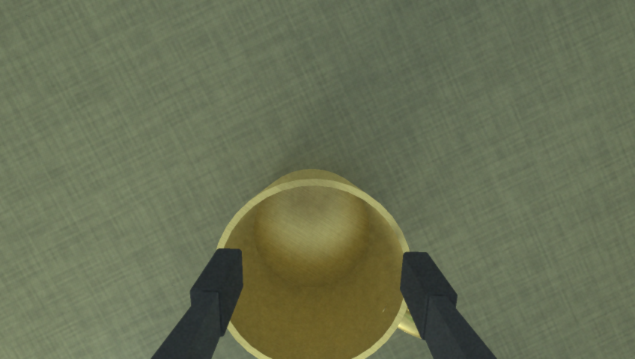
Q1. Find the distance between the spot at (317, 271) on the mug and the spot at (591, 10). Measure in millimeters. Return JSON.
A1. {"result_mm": 272}

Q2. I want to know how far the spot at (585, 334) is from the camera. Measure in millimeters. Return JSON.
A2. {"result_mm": 247}

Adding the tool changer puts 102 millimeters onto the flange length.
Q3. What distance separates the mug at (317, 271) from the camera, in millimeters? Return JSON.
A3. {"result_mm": 234}

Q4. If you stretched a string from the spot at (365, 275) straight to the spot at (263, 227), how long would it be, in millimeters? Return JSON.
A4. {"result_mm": 79}

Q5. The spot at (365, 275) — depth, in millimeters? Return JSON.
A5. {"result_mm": 208}

